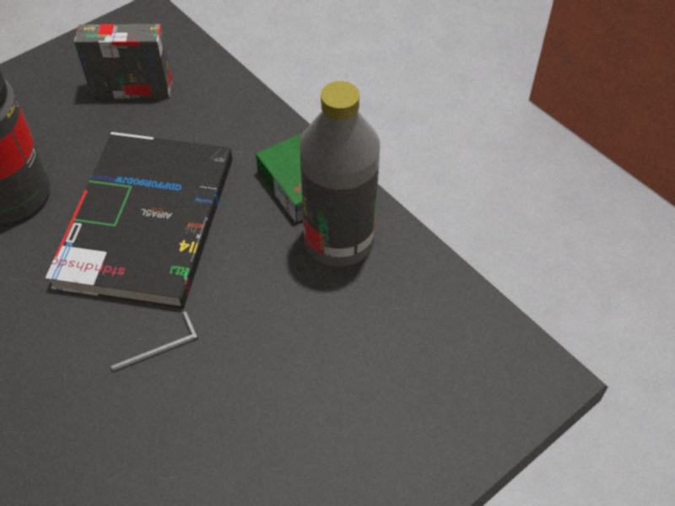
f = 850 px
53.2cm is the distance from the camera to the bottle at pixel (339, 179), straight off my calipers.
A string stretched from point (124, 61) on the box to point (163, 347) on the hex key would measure 24.7cm.
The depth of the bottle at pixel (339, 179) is 53.2cm.
